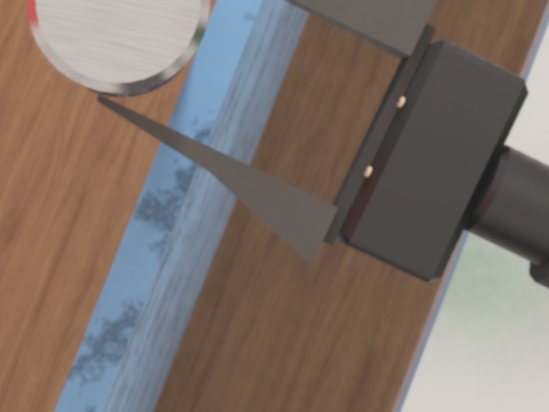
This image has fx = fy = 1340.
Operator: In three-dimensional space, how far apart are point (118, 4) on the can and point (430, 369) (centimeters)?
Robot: 45.9 centimeters
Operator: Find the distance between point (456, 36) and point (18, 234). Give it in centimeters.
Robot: 57.6 centimeters
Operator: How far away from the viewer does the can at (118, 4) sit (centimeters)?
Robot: 53.4 centimeters
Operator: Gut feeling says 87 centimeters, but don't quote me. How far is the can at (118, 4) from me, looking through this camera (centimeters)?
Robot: 53.4 centimeters
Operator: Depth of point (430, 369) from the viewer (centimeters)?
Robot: 91.6 centimeters
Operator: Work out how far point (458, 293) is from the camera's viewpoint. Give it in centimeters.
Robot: 91.9 centimeters
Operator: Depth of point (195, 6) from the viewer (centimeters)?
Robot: 53.8 centimeters
